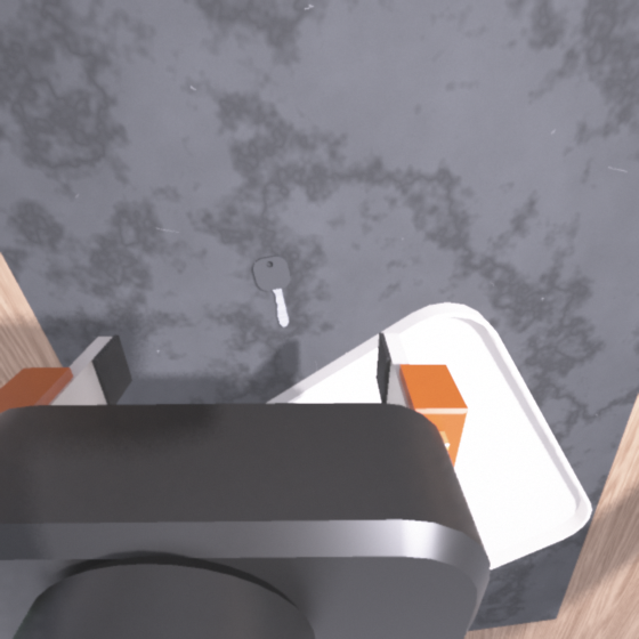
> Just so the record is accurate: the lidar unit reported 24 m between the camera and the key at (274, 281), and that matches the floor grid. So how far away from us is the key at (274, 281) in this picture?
I think there's been a mix-up: it looks like 23.5cm, not 24 m.
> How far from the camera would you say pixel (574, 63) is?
about 19.3cm
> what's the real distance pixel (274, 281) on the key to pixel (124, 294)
about 9.2cm
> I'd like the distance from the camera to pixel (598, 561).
about 42.2cm
